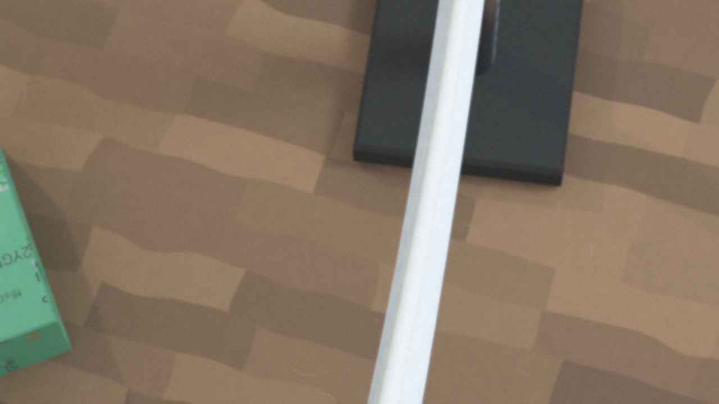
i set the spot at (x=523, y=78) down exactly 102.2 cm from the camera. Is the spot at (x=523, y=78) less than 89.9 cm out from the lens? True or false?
False
